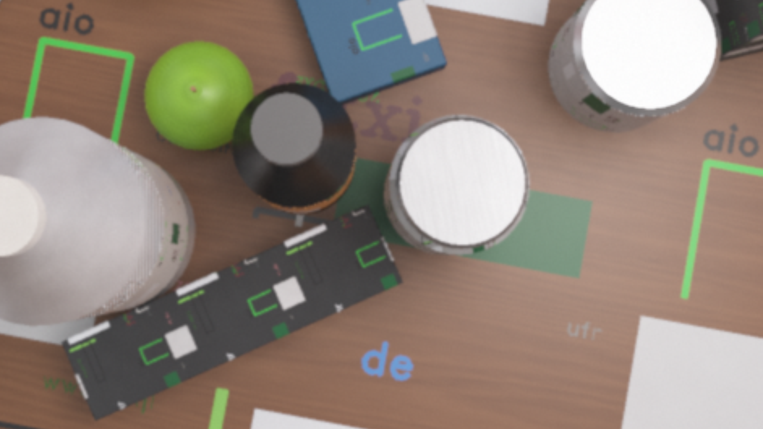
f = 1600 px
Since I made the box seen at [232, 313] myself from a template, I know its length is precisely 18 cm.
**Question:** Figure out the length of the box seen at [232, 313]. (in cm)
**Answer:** 18 cm

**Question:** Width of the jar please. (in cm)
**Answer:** About 7 cm

